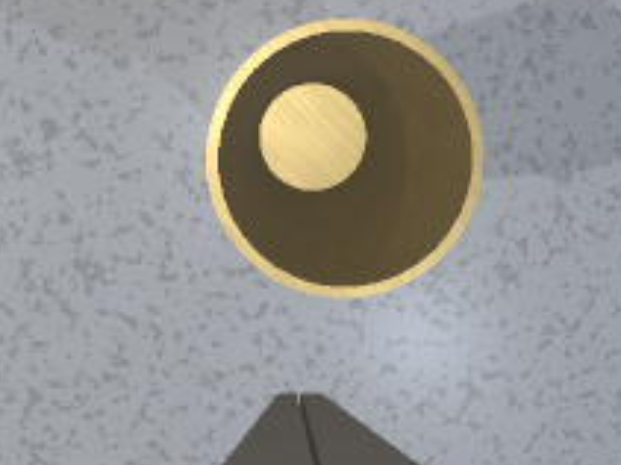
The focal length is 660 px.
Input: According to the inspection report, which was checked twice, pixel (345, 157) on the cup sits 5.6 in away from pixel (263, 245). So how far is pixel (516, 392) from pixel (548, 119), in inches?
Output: about 6.9 in
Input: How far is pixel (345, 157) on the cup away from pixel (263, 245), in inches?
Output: 5.6 in
